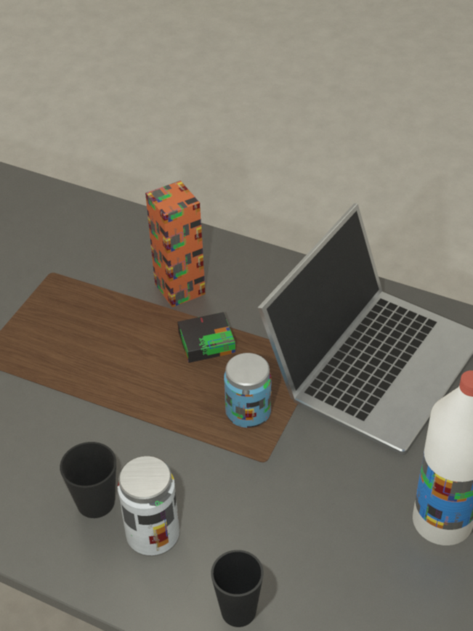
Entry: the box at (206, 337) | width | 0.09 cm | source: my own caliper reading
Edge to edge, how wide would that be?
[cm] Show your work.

0.09 cm can't be right, so I'll go by the picture.
Depth ≈ 172.3 cm
Endpoints: (182, 342), (230, 331)
Size in the image = √((230 - 182)² + (342 - 331)²) = 49 px
Focal length ≈ 1010 px
True size = depth · size in the image / focal length = 172.3 · 49 / 1010 = 8.4 cm
